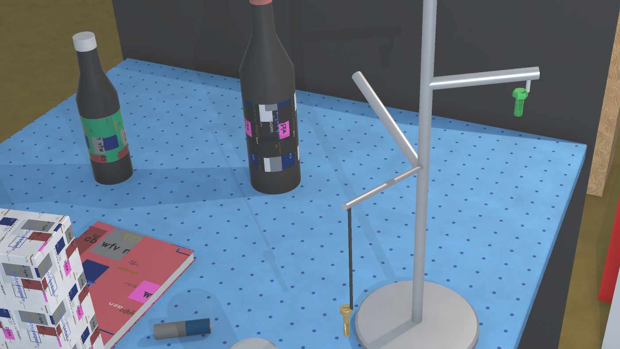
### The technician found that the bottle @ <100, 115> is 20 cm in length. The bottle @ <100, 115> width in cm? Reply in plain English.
4.9 cm

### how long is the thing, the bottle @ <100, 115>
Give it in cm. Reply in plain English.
It's 20 cm.

